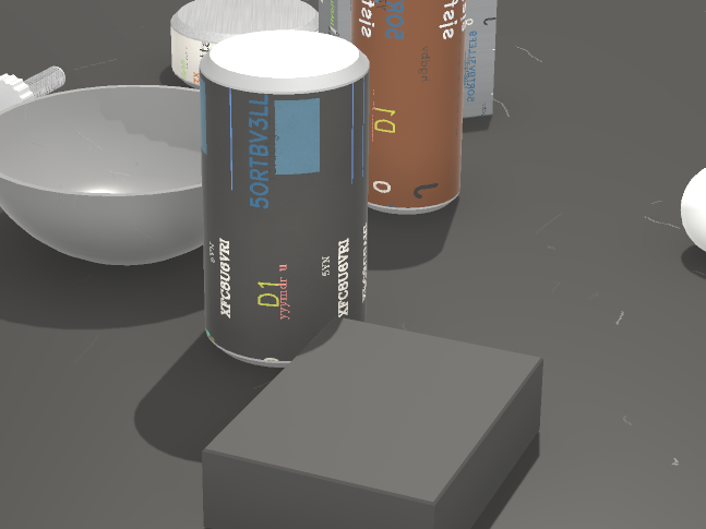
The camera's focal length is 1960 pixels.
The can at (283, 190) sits 0.743 metres from the camera.
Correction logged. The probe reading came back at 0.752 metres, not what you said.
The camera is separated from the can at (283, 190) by 0.752 metres.
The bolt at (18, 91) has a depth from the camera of 1.013 metres.
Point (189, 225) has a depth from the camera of 0.844 metres.
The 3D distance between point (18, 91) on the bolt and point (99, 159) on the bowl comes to 0.098 metres.
